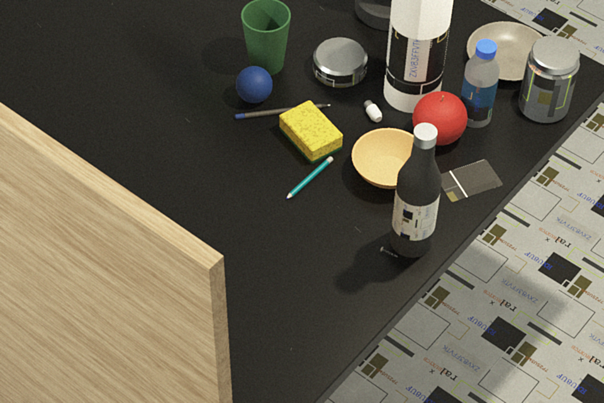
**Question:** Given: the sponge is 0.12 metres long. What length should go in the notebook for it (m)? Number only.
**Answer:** 0.12

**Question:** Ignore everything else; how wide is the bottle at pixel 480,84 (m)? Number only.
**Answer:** 0.06

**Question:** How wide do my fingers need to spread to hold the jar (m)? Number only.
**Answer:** 0.1

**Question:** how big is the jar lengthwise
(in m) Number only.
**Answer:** 0.17

